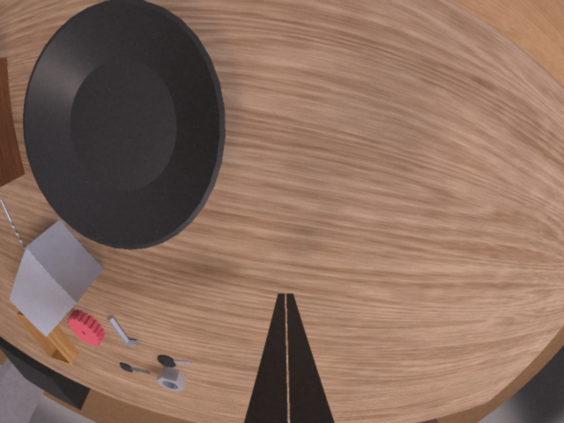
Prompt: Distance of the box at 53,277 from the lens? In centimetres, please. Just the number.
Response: 14.5

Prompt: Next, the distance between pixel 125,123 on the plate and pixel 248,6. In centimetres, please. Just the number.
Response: 10.3

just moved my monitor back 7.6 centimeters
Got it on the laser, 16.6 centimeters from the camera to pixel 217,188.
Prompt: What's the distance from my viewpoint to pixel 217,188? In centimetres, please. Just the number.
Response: 16.6

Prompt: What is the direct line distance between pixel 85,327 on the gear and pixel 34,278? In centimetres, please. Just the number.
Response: 10.4

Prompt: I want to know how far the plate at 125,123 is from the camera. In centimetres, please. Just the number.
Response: 14.2

